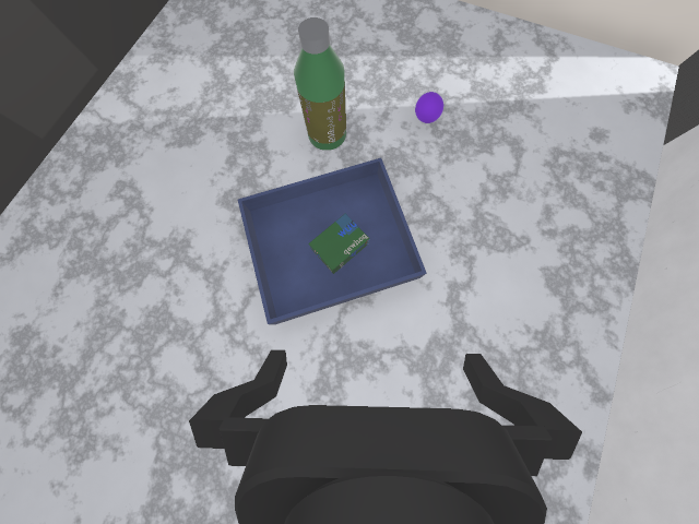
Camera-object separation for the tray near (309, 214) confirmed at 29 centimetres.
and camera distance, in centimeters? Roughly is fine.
29 centimetres from the camera.
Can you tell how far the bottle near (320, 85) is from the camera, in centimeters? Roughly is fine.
The camera is 23 centimetres from the bottle near (320, 85).
